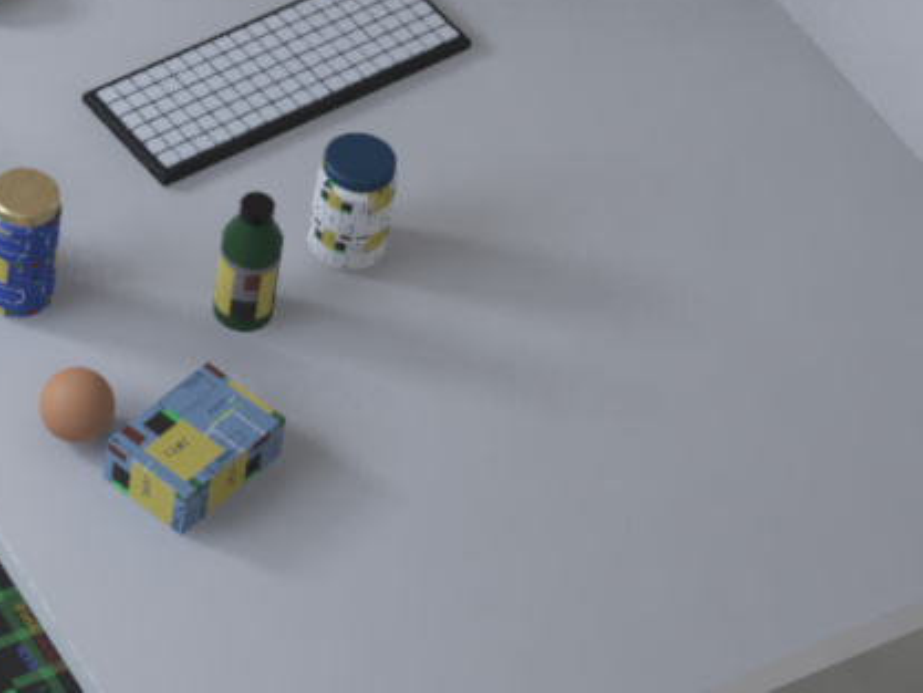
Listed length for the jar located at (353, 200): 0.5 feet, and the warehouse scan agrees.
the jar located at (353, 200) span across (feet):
0.3
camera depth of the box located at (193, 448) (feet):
14
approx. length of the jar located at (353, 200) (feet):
0.5
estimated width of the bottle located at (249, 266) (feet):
0.2
